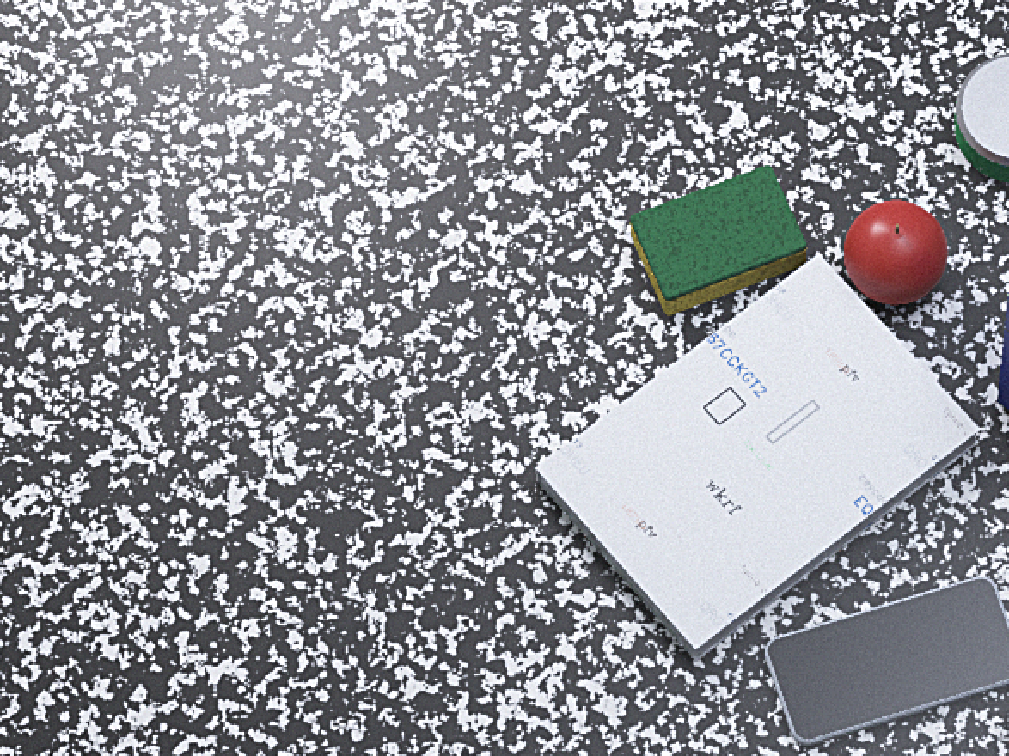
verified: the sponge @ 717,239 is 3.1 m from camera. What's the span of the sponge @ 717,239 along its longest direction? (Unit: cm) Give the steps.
Distance from the camera ≈ 310.0 cm, as given
Edges: (644, 267), (791, 212)
Apparent size = √((791 - 644)² + (267 - 212)²) = 157 px
Focal length ≈ 5490 px
Actual size = distance from the camera · apparent size / focal length = 310.0 · 157 / 5490 = 8.9 cm
